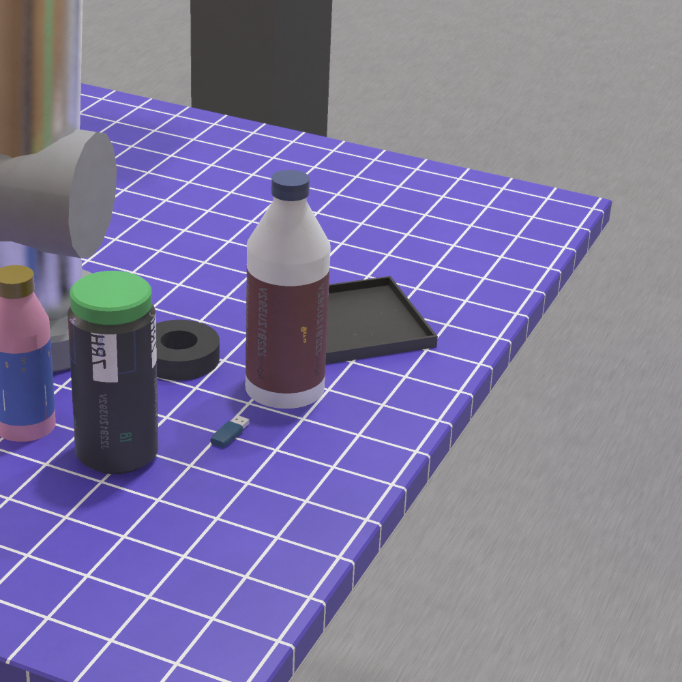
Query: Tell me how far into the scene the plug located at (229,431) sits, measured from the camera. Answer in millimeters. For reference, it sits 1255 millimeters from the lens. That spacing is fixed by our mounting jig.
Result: 1255
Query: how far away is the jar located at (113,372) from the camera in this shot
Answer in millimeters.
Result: 1157
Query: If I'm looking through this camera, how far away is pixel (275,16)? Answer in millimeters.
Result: 3161
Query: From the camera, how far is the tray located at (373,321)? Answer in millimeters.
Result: 1422
